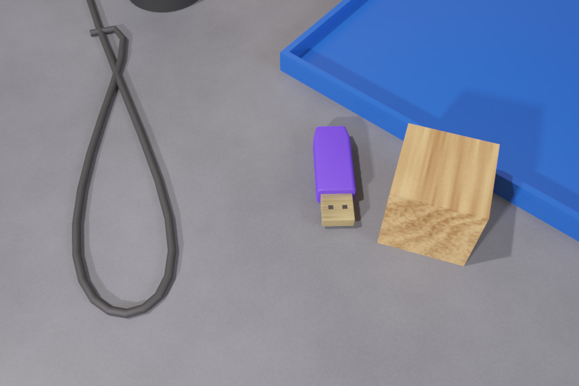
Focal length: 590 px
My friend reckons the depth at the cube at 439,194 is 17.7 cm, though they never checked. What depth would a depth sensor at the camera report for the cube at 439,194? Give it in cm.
19.2 cm.
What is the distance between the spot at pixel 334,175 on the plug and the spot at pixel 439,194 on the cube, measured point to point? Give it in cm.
4.6 cm.
